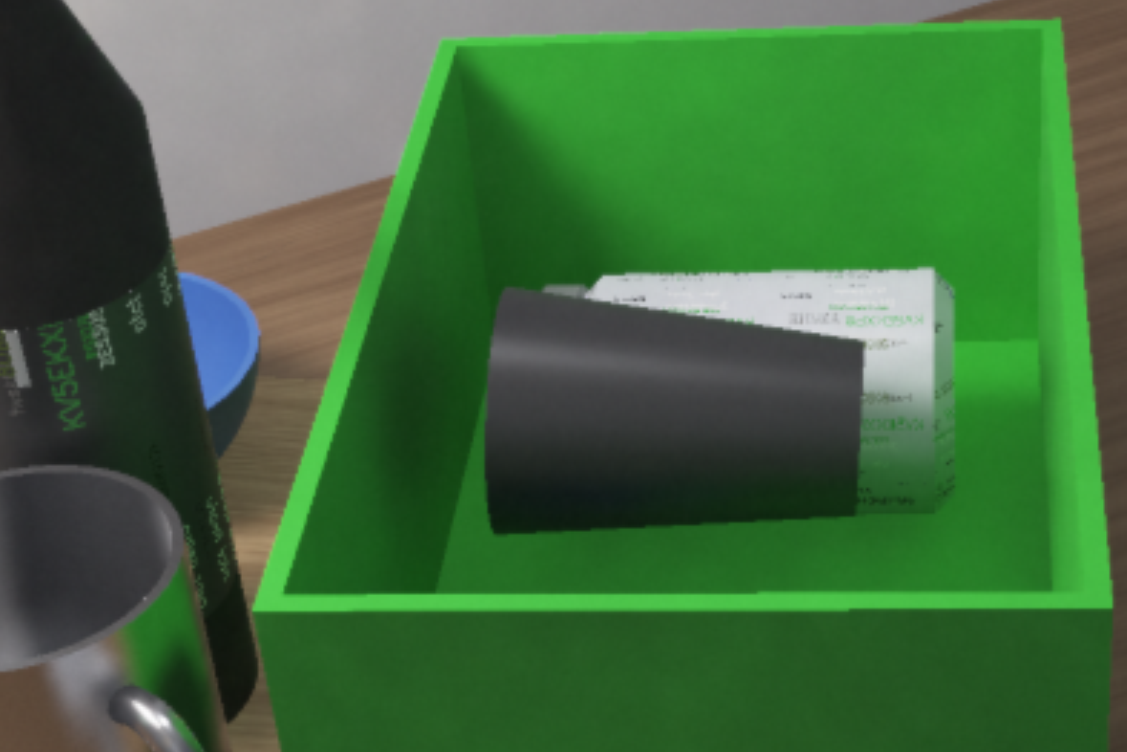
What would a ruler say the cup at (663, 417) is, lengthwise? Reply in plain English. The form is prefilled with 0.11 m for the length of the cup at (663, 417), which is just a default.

It's 0.102 m long.

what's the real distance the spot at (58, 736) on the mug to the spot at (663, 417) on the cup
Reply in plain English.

Roughly 0.189 m.

